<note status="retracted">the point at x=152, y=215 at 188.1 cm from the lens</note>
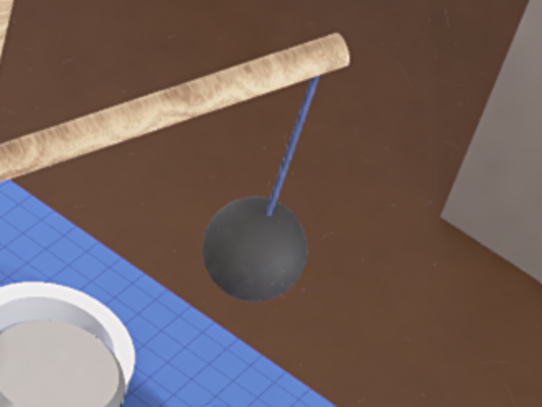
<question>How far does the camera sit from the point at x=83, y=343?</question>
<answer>114.8 cm</answer>
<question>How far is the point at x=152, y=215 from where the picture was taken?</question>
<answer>237.7 cm</answer>
